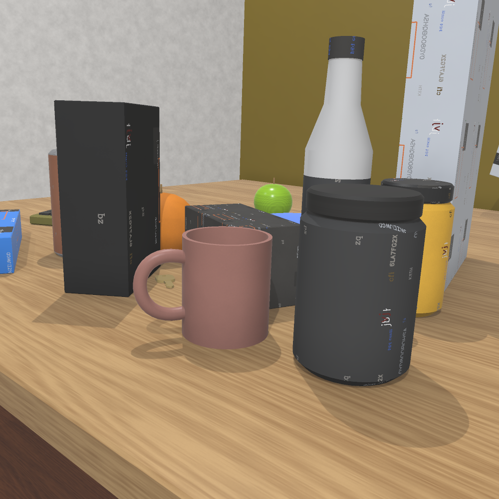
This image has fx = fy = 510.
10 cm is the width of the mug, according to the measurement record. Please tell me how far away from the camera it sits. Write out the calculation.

Actual size = 10.0 cm, as given
Edge pixels: (132, 283), (269, 289)
Apparent size = √((269 − 132)² + (289 − 283)²) = 137 px
Distance = focal length × actual size ÷ apparent size = 510 × 10.0 ÷ 137 = 37.2 cm
